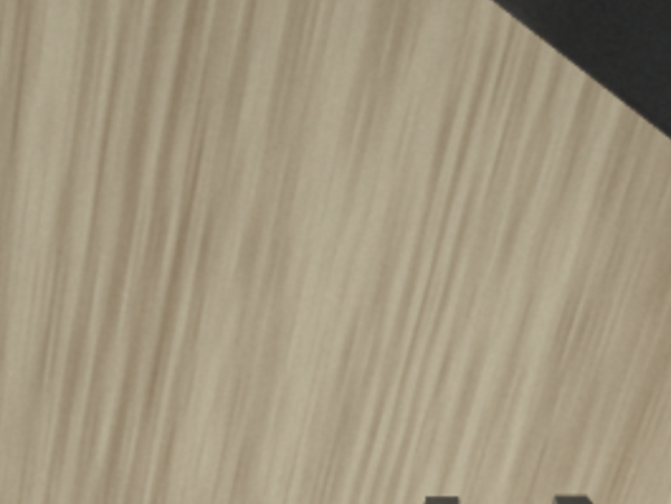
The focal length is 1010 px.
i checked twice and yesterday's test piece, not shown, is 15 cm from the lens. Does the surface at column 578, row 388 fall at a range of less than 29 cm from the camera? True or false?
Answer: true
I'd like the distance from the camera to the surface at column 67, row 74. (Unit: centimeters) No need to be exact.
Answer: 19 cm
